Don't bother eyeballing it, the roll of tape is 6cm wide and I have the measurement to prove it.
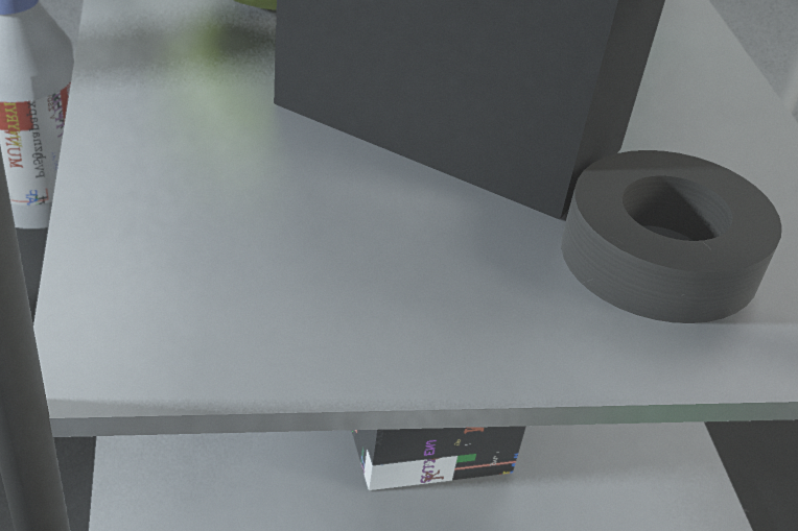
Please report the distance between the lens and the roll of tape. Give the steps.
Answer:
Actual size ≈ 6.0 cm, as given
Endpoints: (570, 204), (766, 269)
Apparent size = √((766 - 570)² + (269 - 204)²) = 206 px
Focal length ≈ 1070 px
Depth = focal length · actual size / apparent size = 1070 · 6.0 / 206 = 31.2 cm
